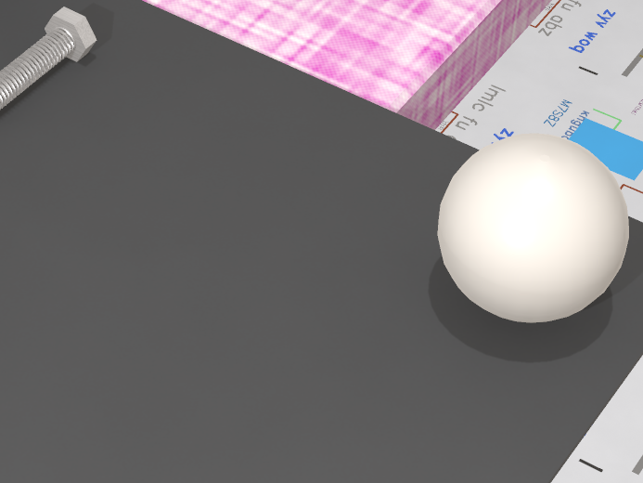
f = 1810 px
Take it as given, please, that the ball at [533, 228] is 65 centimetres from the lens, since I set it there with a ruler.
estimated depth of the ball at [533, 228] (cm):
65
